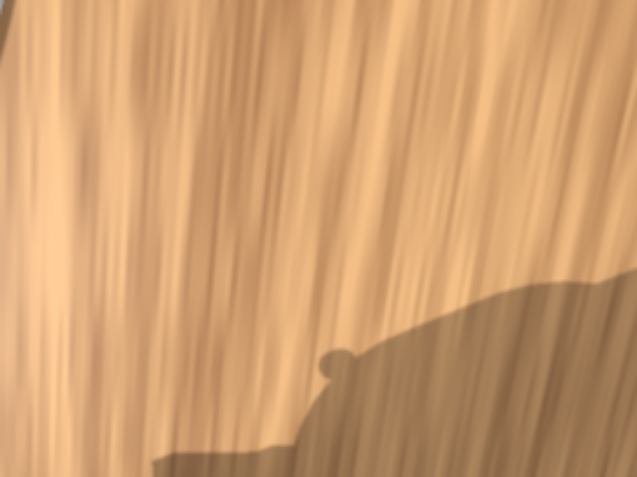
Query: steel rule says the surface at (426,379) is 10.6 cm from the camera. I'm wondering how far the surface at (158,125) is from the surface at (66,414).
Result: It comes to 4 cm.
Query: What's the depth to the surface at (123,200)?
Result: The depth is 9.7 cm.
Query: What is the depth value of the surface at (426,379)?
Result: From what you told me, 10.6 cm.
